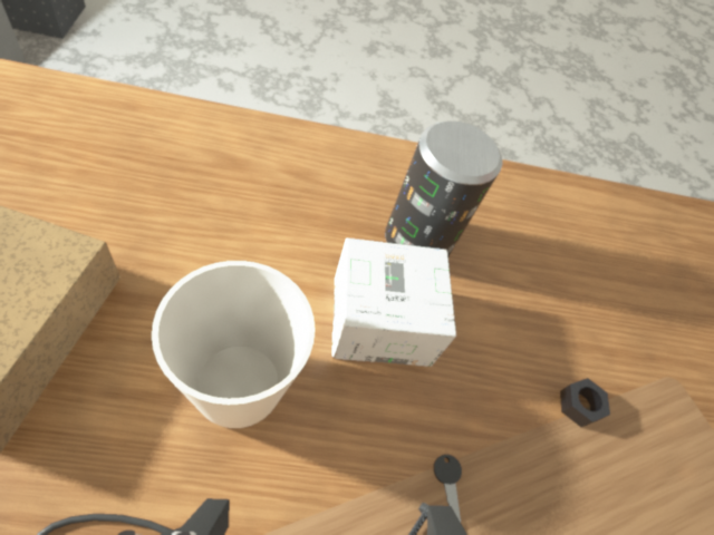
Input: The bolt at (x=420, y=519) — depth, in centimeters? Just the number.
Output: 33.8
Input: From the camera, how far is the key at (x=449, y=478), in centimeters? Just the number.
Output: 36
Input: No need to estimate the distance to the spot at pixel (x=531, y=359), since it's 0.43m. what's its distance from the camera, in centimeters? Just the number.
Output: 43
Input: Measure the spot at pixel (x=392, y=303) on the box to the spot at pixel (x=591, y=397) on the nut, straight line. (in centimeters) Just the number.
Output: 19.3
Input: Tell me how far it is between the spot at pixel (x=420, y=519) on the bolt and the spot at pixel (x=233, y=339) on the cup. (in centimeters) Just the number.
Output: 18.2
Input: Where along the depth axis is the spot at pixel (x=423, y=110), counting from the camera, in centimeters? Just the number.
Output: 206
